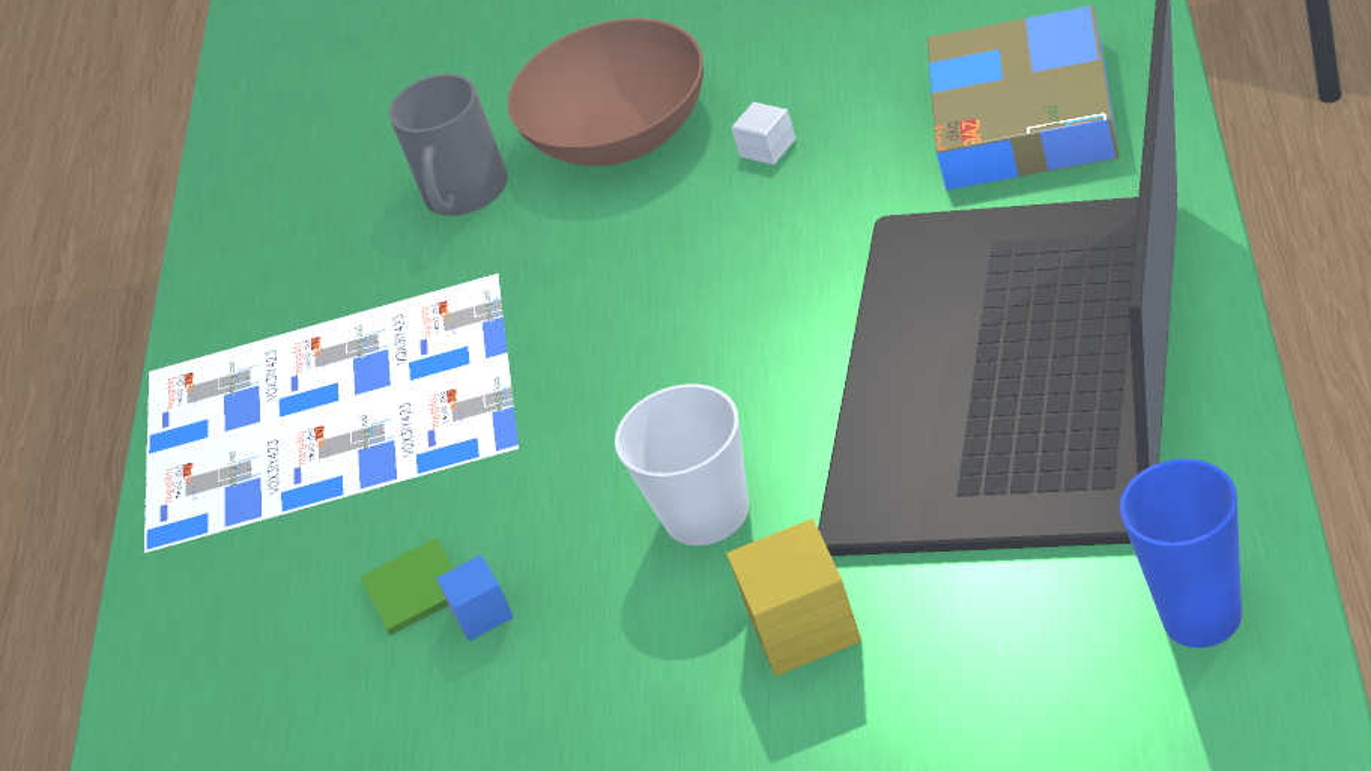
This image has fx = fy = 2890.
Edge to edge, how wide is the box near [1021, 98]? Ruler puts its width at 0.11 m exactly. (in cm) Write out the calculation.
True span: about 11.0 cm (from the question)
Answer: 11.0 cm
